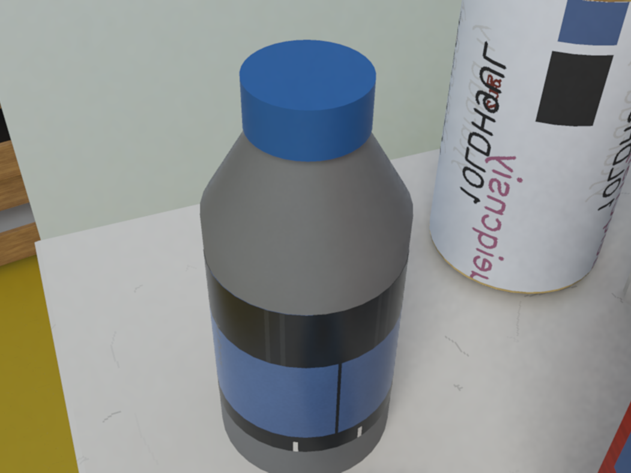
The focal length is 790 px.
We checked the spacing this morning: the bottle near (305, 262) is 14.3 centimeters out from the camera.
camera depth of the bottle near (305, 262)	14.3 centimeters.
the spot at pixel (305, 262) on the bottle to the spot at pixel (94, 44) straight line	31.6 centimeters.
